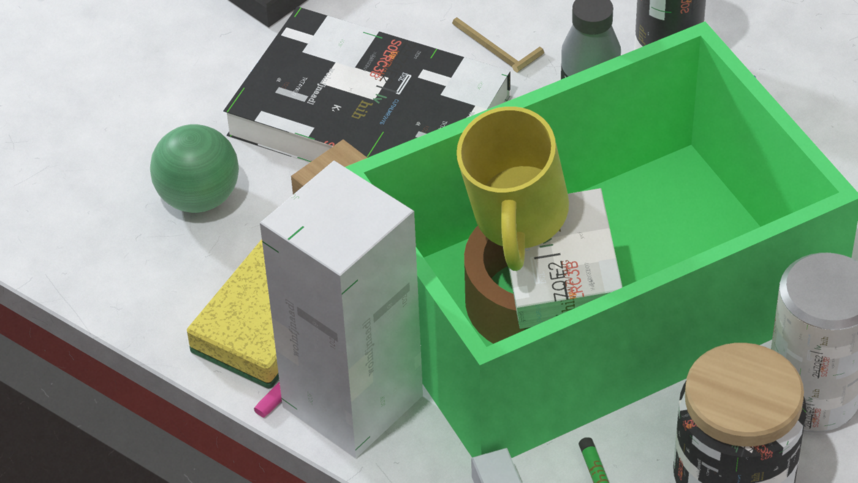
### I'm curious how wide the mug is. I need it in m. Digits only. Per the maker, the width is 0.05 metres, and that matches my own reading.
0.05

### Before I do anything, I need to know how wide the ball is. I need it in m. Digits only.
0.05

